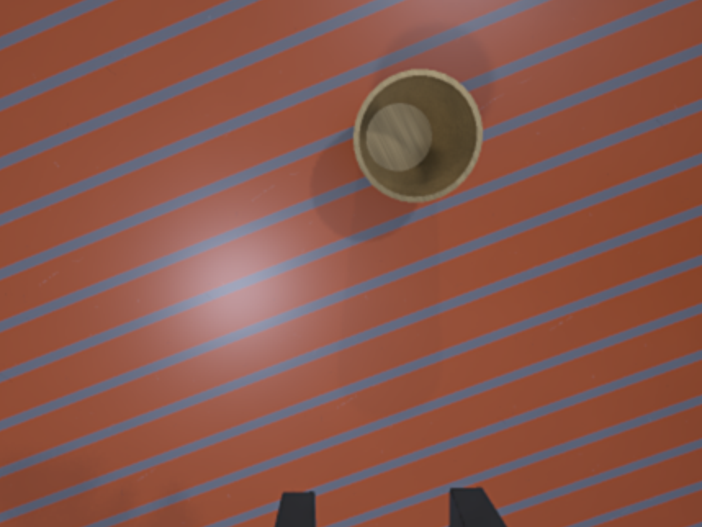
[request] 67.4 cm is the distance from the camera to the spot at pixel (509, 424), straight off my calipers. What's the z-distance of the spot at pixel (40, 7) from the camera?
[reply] About 58.1 cm
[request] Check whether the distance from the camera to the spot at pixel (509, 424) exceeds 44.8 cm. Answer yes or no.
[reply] Yes
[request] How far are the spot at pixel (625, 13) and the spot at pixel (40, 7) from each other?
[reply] About 49.4 cm
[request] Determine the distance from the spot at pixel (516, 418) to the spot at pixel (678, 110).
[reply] About 31.2 cm
